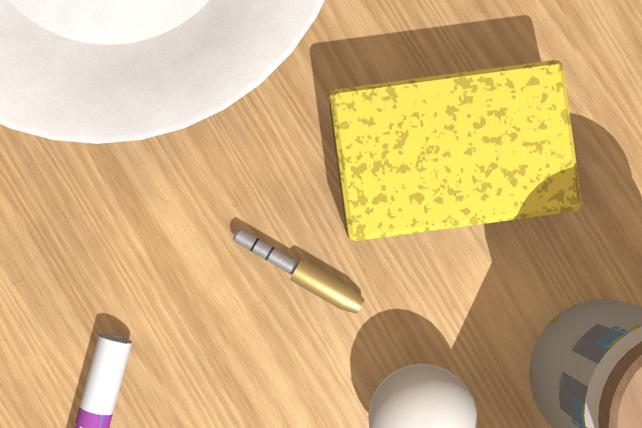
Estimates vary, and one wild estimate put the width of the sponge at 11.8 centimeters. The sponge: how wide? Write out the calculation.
Depth ≈ 36.2 cm
Edge pixels: (445, 75), (465, 225)
Span in the image = √((465 − 445)² + (225 − 75)²) = 151 px
Focal length ≈ 900 px
True span = depth × span in the image / focal length = 36.2 × 151 / 900 = 6.1 cm
